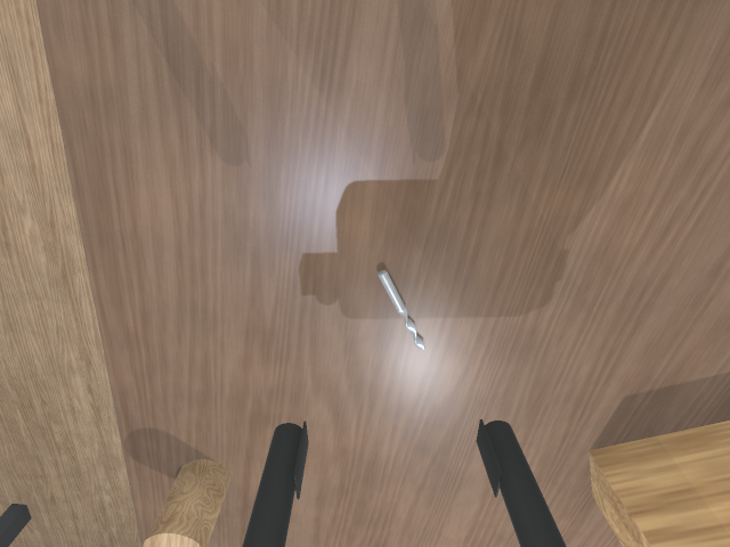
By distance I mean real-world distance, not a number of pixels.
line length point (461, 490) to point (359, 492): 3.4 inches
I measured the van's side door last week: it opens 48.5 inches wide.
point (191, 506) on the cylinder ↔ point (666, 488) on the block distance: 13.1 inches
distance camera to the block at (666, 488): 9.7 inches
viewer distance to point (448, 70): 6.8 inches
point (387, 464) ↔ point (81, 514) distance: 67.4 inches
